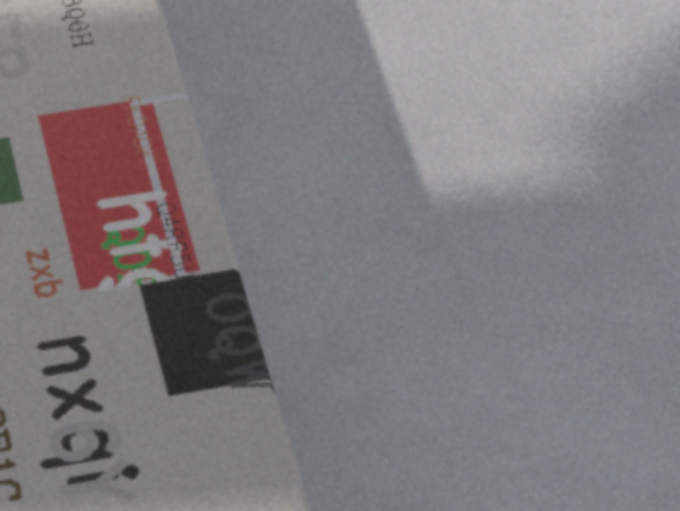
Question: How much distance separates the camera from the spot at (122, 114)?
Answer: 42.8 cm

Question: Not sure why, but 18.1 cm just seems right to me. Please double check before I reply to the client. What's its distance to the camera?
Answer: 42.8 cm

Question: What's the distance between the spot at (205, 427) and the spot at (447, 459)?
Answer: 5.7 cm

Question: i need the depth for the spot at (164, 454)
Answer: 38.5 cm

